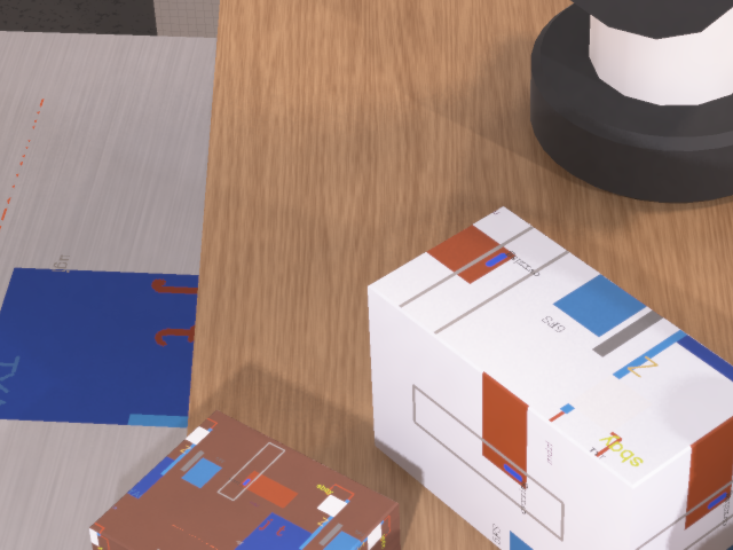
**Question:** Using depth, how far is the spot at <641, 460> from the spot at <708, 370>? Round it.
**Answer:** About 2 inches, straight-line.

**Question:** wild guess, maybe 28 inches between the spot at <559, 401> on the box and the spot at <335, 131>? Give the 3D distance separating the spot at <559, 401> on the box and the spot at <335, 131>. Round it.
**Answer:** My estimate is 11 inches.

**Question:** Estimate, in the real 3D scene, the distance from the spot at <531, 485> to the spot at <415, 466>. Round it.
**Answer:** My estimate is 3 inches.

